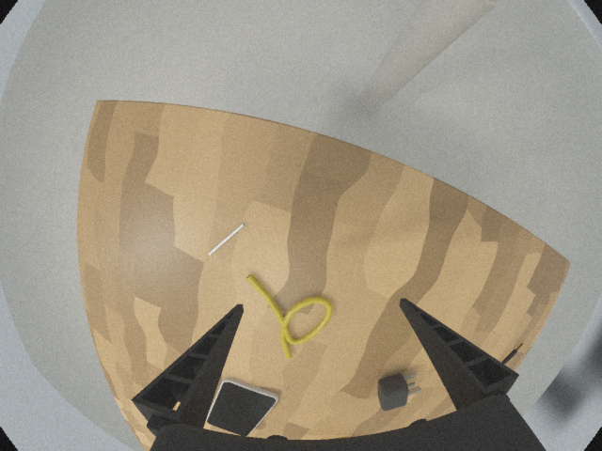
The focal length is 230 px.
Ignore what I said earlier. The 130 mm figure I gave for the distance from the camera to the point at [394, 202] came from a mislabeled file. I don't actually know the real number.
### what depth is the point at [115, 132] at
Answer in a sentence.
Its depth is about 169 mm.

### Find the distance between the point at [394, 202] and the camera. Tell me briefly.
About 178 mm.

